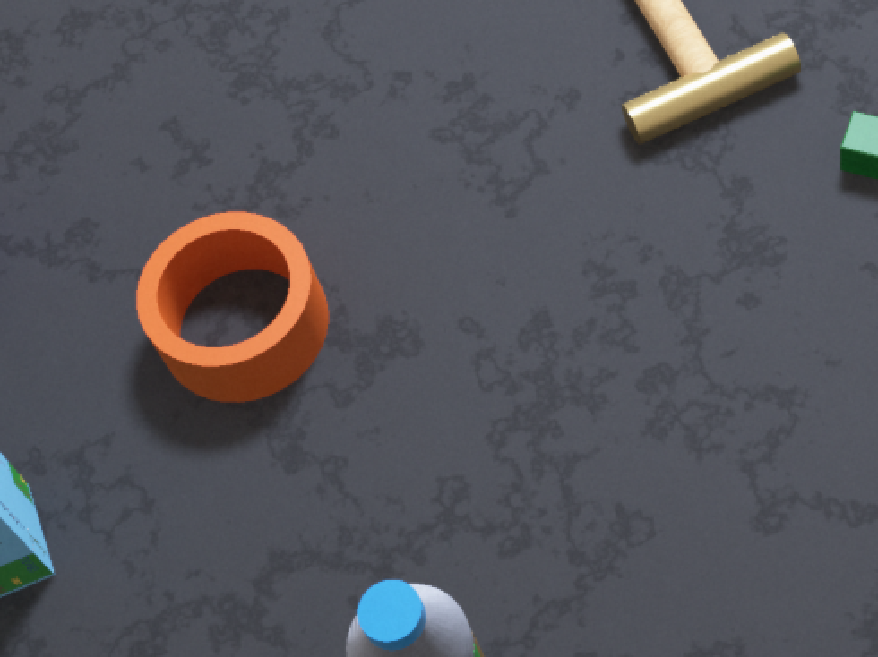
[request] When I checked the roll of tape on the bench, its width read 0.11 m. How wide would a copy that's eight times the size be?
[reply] 0.88 m
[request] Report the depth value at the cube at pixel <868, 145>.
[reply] 1.41 m
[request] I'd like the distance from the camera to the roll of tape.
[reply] 1.4 m
